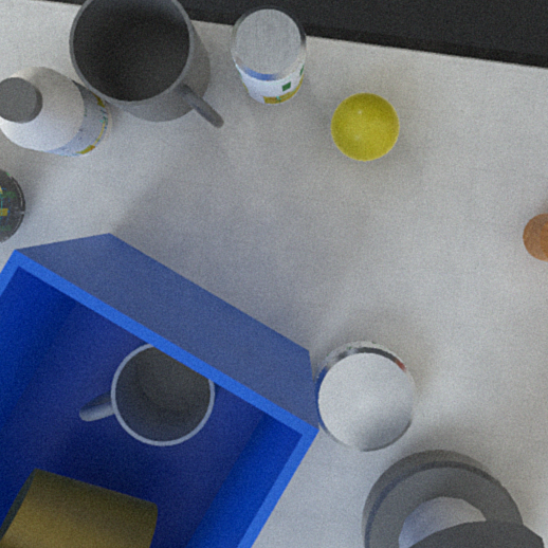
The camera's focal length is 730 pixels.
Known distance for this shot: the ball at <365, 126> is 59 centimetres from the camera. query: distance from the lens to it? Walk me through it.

Distance ≈ 59.0 cm (as stated)
So the depth is 59.0 cm.
